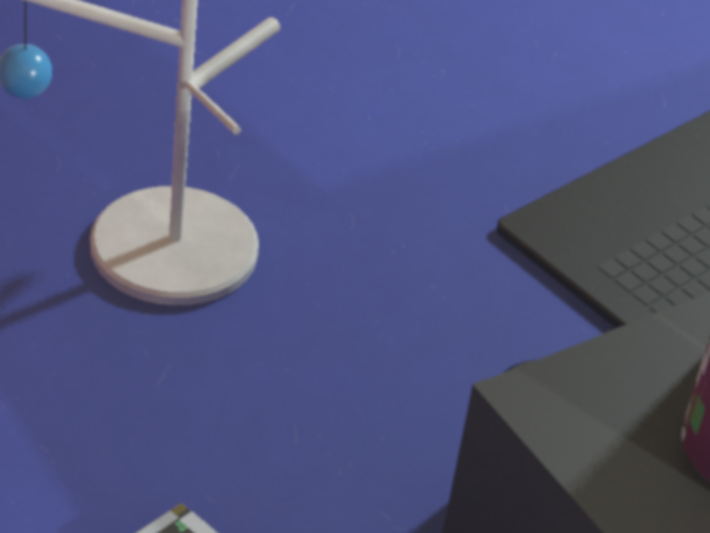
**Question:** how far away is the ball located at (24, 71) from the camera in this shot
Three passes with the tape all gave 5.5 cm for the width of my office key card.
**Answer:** Roughly 146.3 cm

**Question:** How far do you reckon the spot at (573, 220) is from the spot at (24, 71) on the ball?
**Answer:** Roughly 46.6 cm

